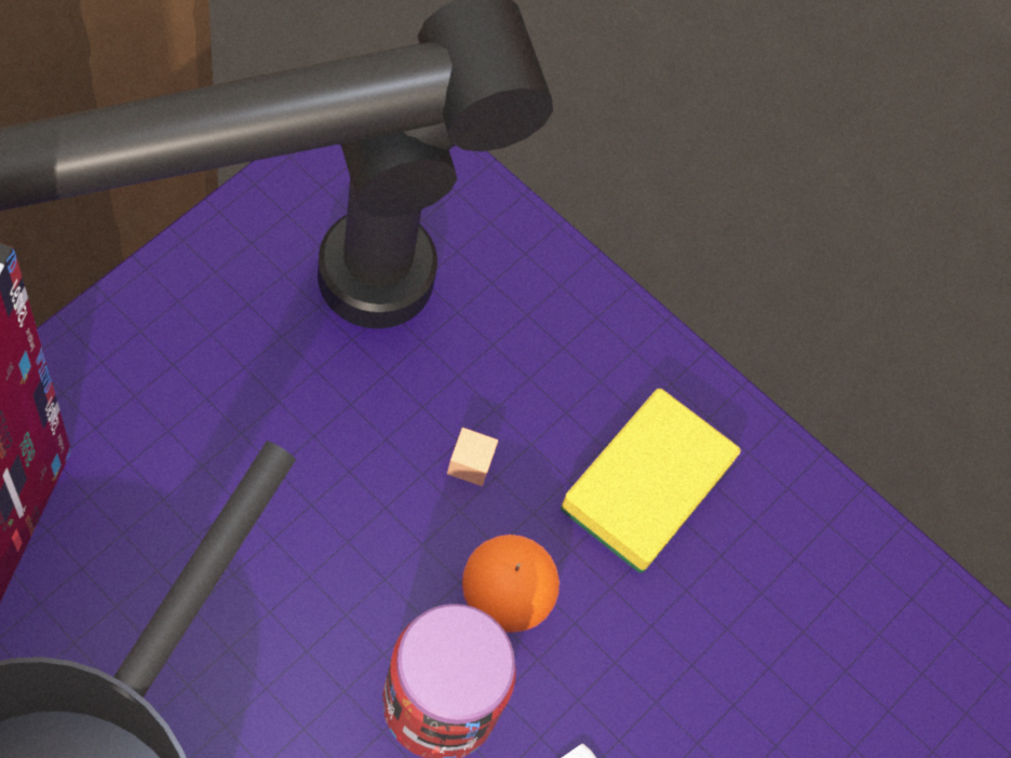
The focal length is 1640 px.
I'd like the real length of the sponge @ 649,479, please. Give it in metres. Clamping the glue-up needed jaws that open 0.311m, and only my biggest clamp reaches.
Maybe 0.113m.
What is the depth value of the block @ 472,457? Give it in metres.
It's roughly 1.121m from the lens.
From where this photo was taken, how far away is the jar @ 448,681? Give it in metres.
It's 0.966m away.
